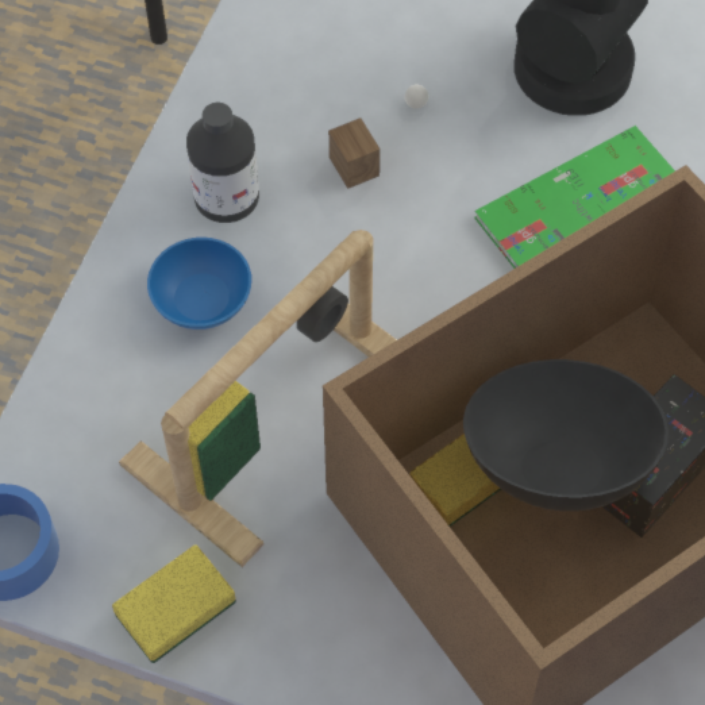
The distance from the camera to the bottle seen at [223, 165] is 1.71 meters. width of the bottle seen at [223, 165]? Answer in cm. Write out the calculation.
Depth ≈ 171.0 cm, as given
Edge pixels: (189, 165), (255, 159)
Size in the image = sqrt((255 - 189)^2 + (165 - 159)^2) = 66 px
Focal length ≈ 1700 px
Physical size = depth * size in the image / focal length = 171.0 * 66 / 1700 = 6.6 cm
